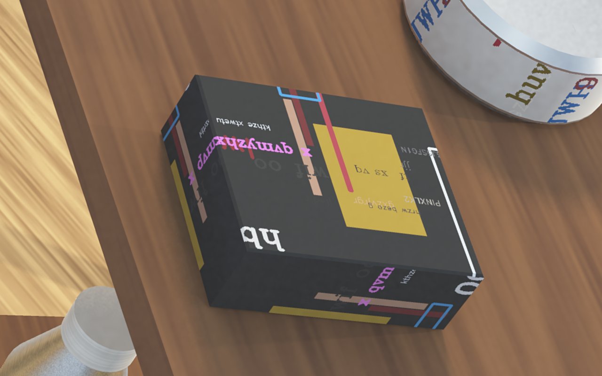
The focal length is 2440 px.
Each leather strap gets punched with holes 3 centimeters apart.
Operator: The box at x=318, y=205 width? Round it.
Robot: 9 centimeters
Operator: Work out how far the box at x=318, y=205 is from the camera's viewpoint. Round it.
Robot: 75 centimeters
